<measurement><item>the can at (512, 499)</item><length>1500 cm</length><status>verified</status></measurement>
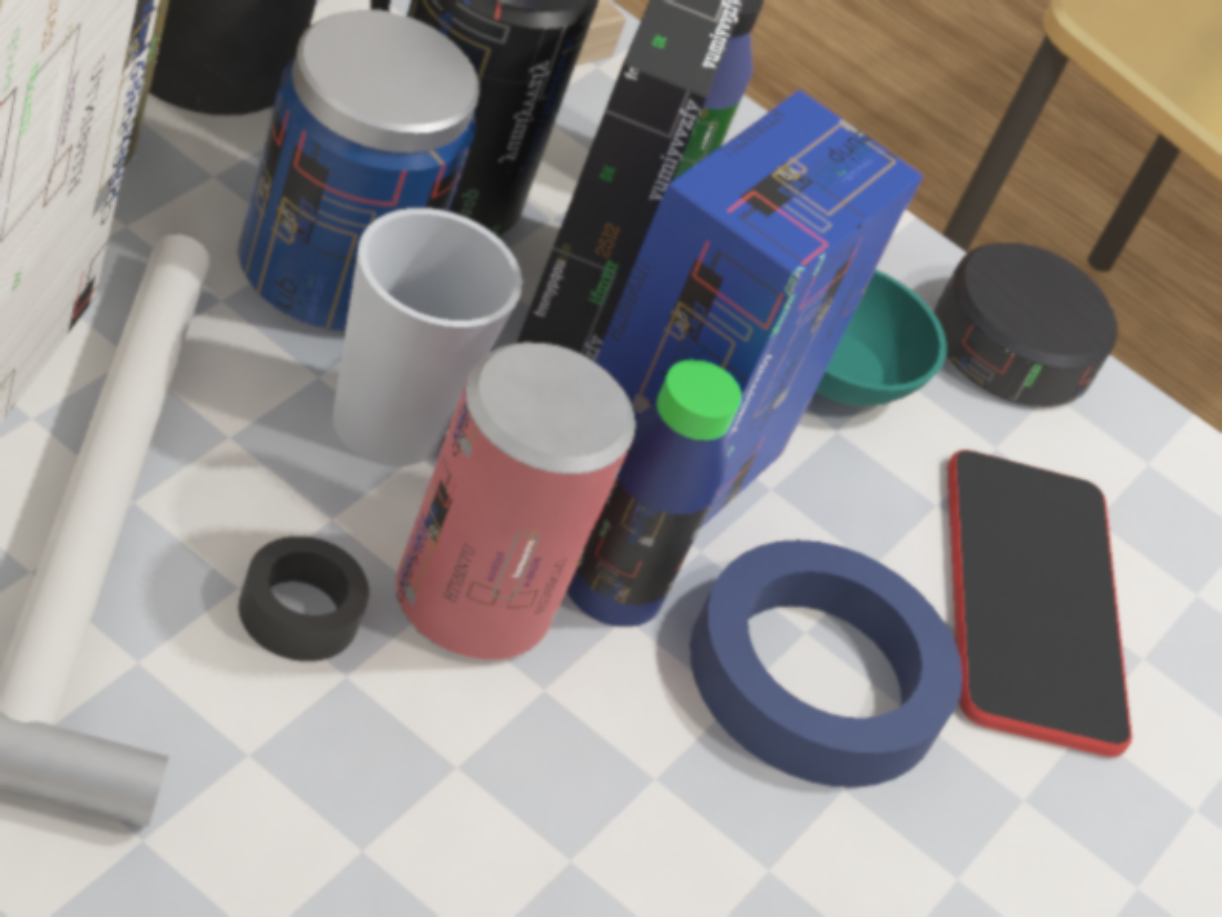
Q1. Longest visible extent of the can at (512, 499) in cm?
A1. It looks closer to 13.3 cm, so I'd double-check that 1500 cm.

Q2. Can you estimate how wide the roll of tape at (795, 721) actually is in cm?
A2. About 10.9 cm.

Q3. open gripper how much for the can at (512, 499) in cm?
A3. Approximately 6.5 cm.

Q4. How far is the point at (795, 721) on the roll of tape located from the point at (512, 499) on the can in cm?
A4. Around 15.6 cm, point to point.

